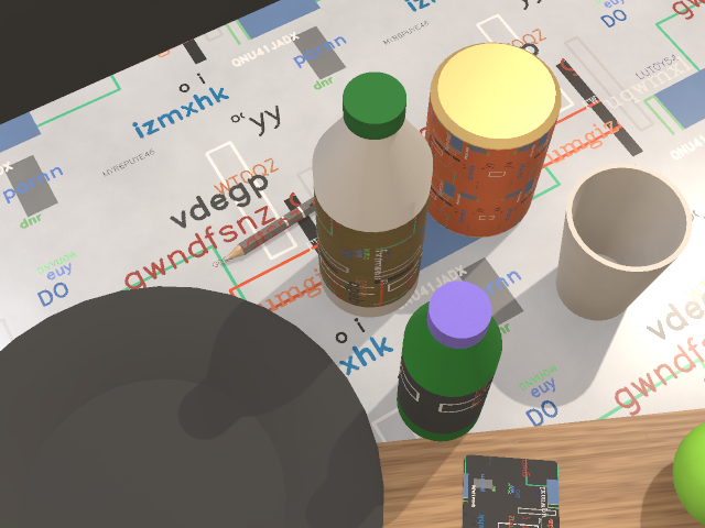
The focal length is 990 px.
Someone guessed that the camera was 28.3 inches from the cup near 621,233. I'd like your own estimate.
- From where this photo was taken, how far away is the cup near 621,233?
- Estimated at 23.8 inches.
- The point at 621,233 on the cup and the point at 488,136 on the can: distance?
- Somewhere around 4.8 inches.
